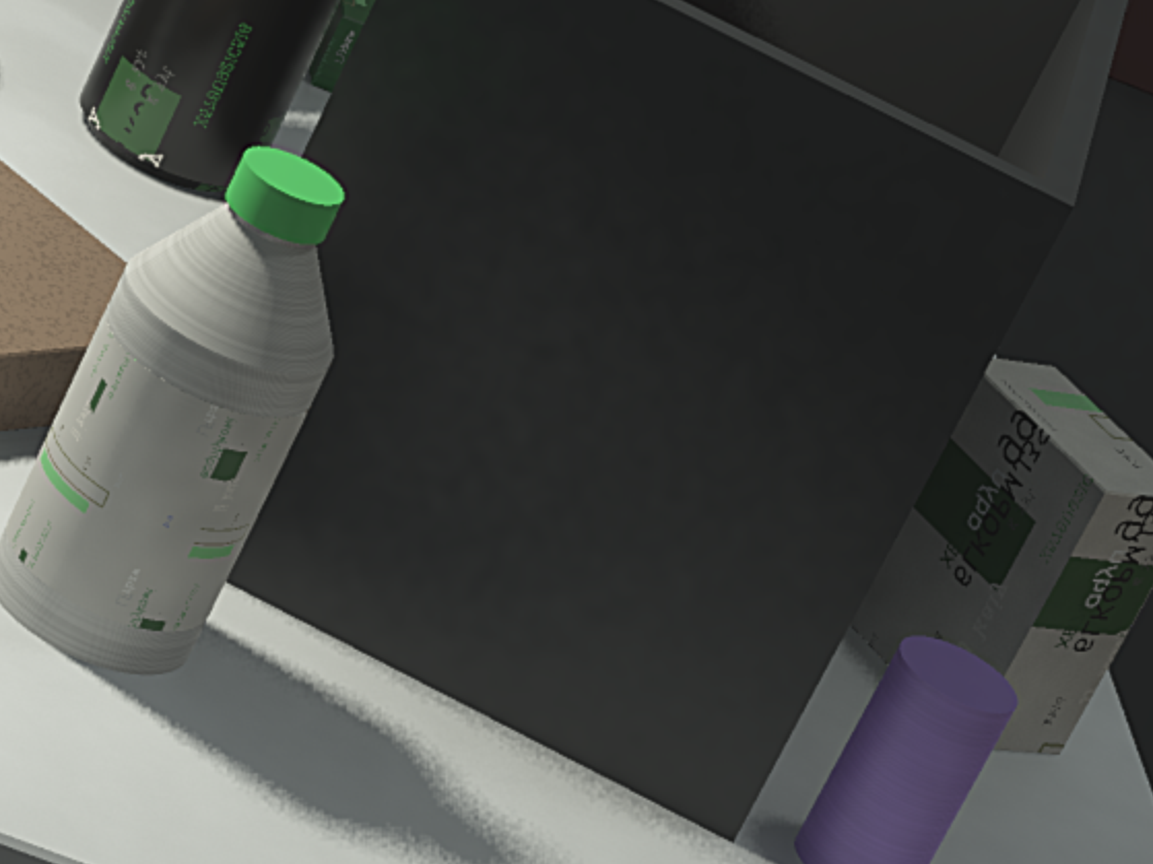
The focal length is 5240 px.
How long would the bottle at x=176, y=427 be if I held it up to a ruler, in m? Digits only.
0.15
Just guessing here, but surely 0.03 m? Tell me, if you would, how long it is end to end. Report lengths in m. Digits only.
0.15
